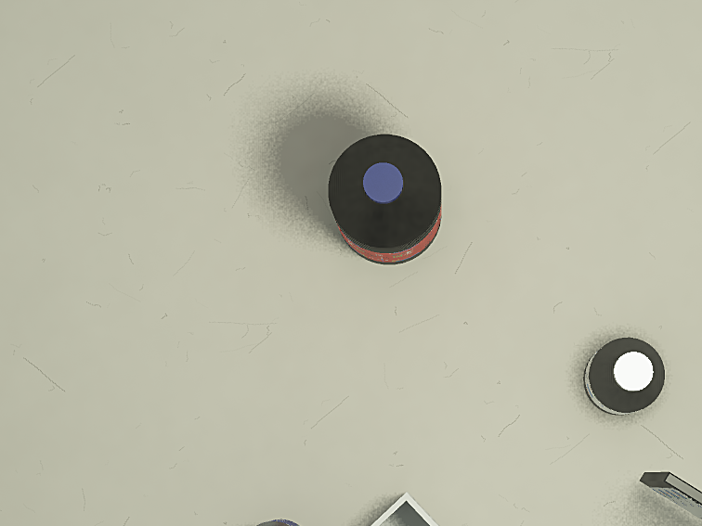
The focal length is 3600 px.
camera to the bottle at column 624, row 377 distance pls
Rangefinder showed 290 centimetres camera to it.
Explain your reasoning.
Depth = 290.0 cm, as given
Answer: 290.0 cm
